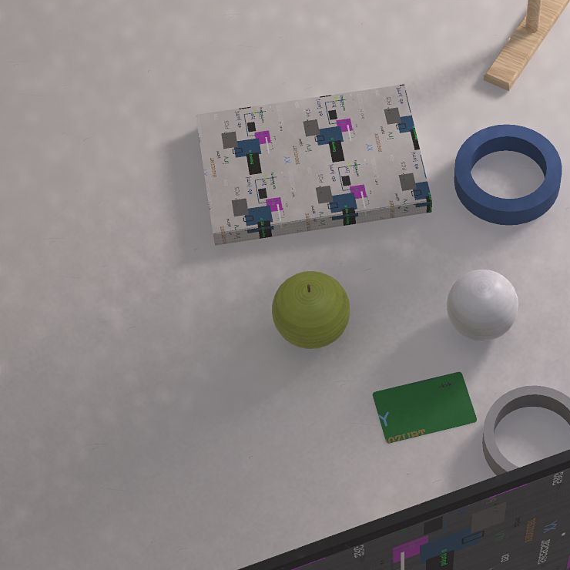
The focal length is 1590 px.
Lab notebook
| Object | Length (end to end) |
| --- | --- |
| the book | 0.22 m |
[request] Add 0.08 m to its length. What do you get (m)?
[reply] 0.3
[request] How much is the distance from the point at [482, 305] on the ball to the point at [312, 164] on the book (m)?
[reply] 0.26
